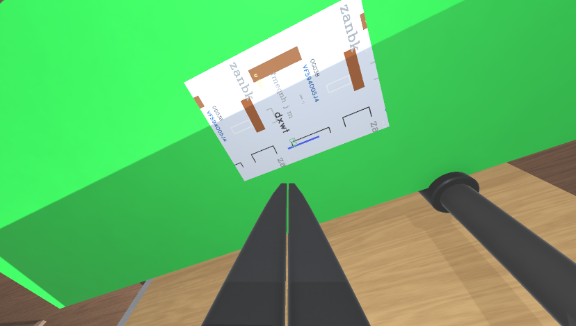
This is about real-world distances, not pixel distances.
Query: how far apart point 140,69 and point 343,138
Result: approximately 363mm
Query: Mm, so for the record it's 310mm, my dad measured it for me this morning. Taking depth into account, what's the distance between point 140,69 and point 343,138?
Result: 310mm
